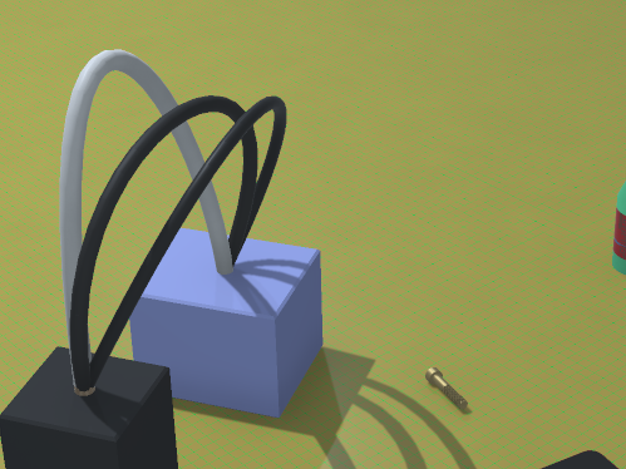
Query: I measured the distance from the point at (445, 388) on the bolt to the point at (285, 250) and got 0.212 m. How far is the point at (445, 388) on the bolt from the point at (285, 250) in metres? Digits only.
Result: 0.212
